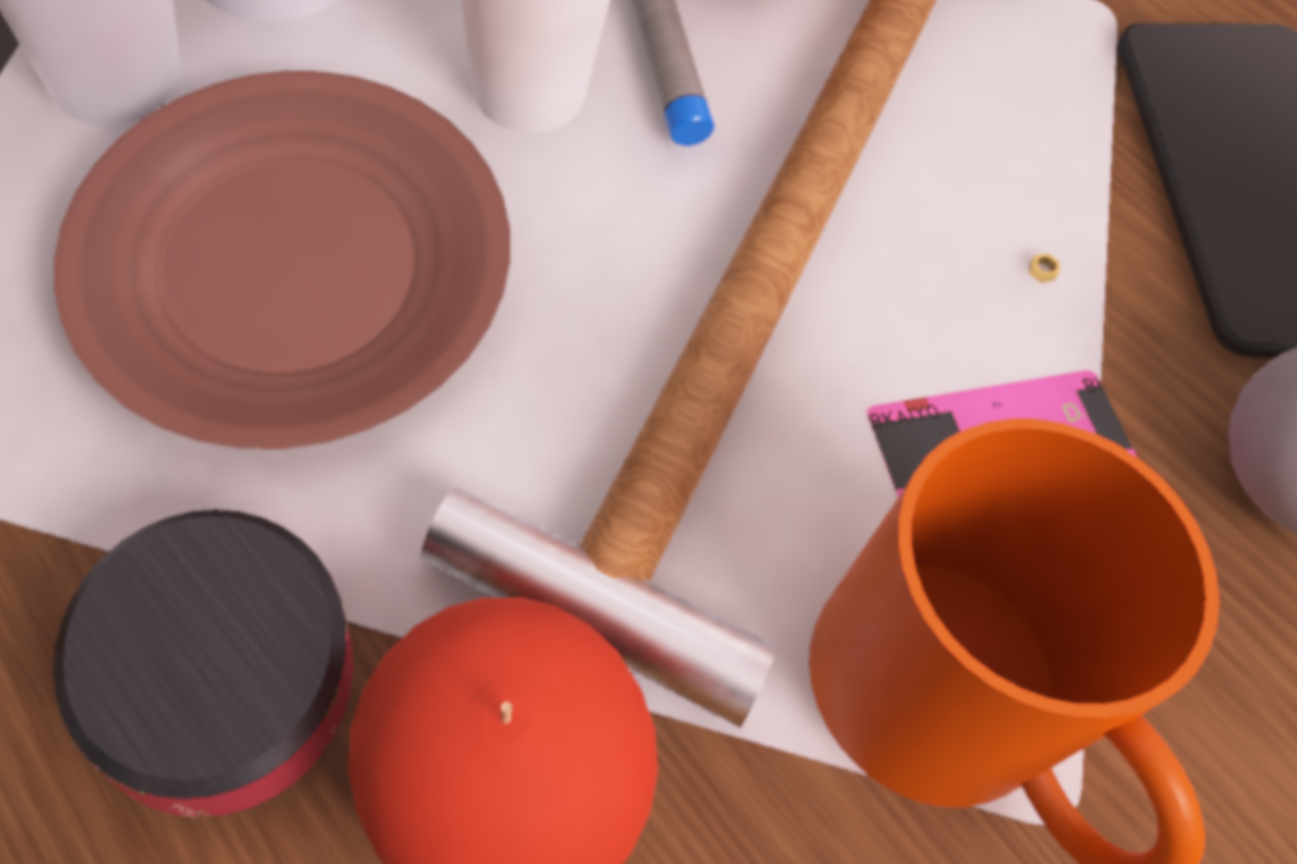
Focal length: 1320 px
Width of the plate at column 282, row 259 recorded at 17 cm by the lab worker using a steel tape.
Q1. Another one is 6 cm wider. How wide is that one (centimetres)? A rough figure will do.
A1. That comes to 23 cm.

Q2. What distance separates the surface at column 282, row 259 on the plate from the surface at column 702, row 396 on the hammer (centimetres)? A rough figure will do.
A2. 17 cm

